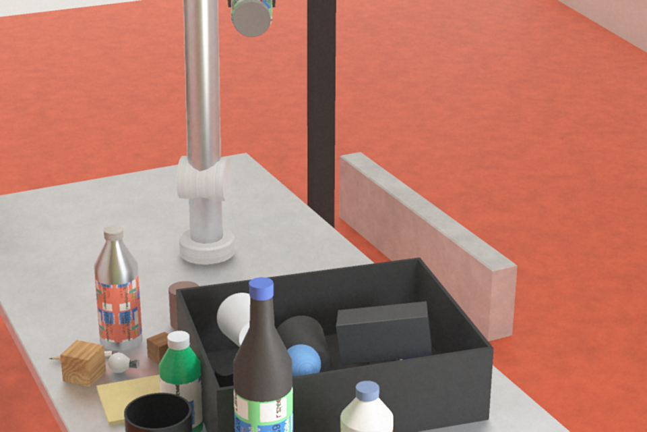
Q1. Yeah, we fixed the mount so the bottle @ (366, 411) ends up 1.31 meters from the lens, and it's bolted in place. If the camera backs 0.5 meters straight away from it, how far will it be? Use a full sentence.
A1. That would be 1.81 meters.

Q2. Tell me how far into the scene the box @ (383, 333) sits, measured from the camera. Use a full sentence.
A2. The box @ (383, 333) has a depth from the camera of 1.48 meters.

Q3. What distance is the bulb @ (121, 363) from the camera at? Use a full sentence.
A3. Seen from the camera, the bulb @ (121, 363) lies at a depth of 1.55 meters.

